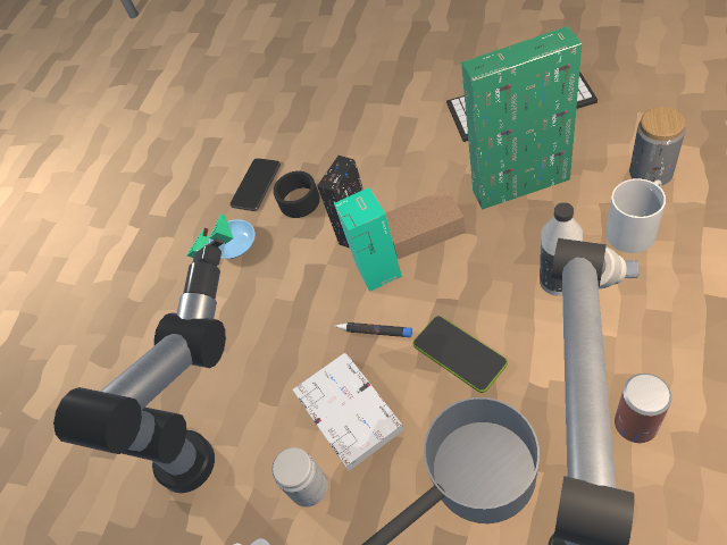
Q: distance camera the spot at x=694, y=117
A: 55.3 inches
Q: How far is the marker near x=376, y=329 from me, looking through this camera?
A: 49.2 inches
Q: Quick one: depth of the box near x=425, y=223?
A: 51.9 inches
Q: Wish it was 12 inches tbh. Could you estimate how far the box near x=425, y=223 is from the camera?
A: 51.9 inches
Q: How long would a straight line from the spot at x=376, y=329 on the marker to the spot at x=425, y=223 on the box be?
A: 9.2 inches
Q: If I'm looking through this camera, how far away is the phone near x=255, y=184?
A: 60.1 inches
